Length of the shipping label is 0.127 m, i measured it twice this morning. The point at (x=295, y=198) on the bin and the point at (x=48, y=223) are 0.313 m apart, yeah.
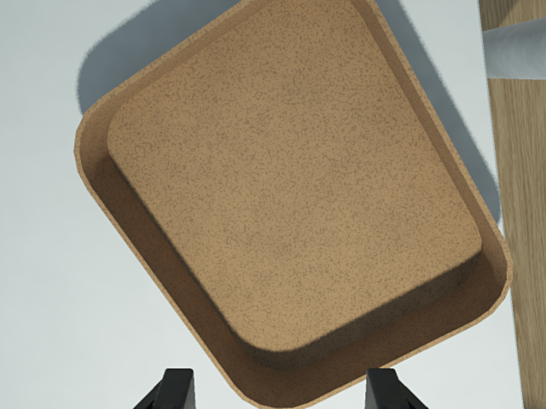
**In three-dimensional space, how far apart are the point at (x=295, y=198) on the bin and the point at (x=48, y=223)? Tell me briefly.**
0.313 m, as you mentioned.

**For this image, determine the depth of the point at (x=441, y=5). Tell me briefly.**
0.531 m.

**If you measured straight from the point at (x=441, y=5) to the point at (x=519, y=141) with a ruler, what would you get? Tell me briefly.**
Straight line: 1.289 m.

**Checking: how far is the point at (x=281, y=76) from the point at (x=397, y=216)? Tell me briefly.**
Straight line: 0.213 m.

